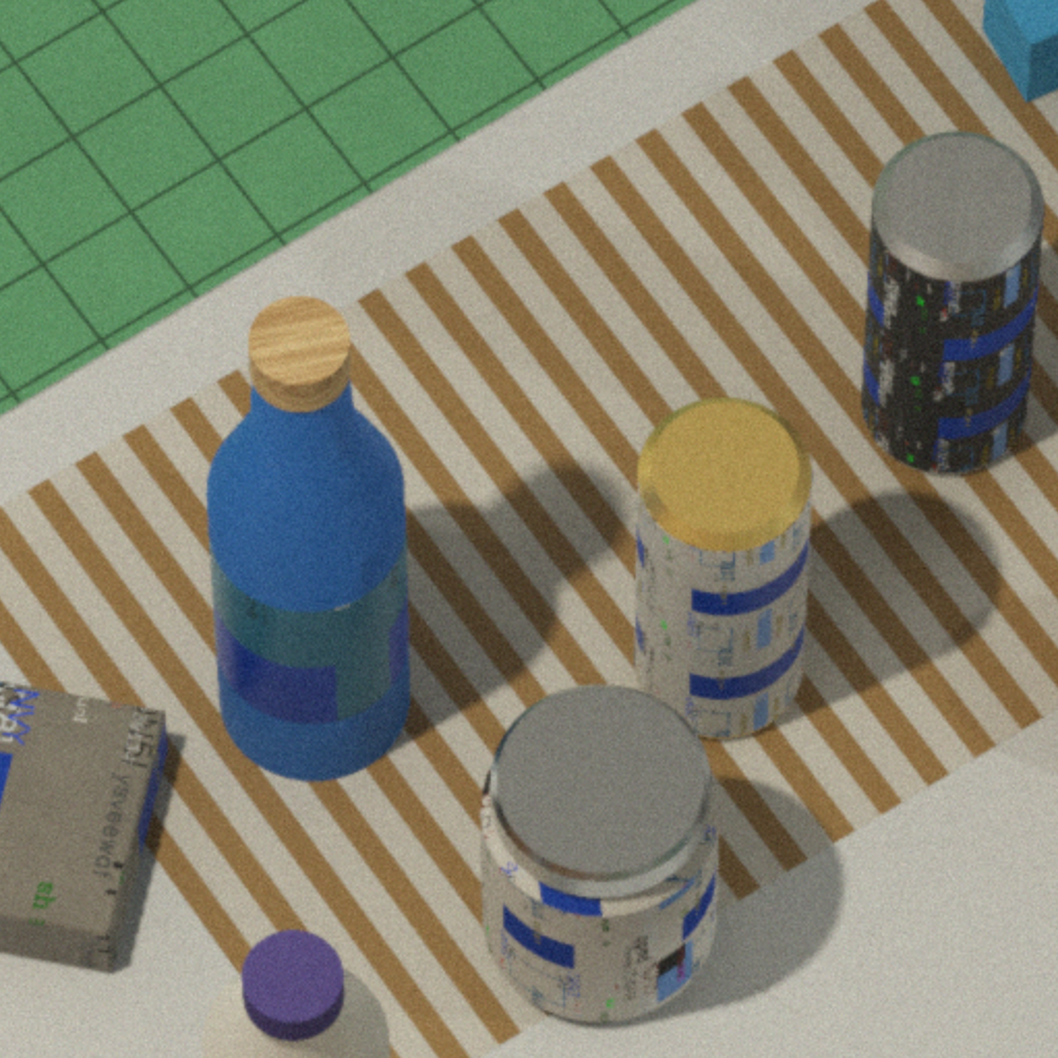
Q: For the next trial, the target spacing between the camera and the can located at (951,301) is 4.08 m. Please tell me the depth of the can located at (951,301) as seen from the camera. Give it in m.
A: 3.18 m
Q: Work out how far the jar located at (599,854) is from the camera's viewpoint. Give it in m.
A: 3.11 m
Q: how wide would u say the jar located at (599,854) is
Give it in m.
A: 0.07 m
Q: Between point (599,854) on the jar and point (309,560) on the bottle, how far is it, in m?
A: 0.12 m
